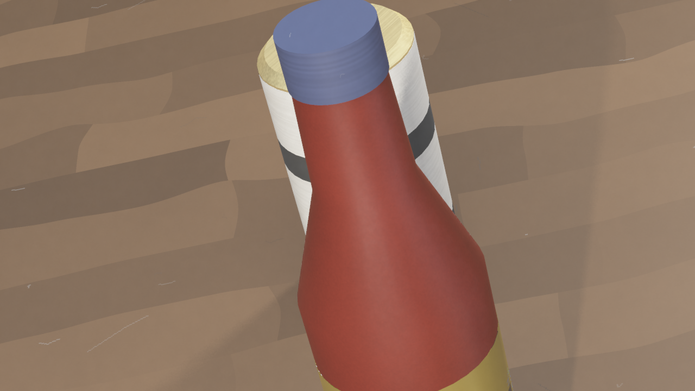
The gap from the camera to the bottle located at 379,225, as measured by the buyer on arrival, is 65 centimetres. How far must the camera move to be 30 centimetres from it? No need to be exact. That would be 35 centimetres.
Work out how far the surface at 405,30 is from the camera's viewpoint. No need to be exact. The depth is 91 centimetres.
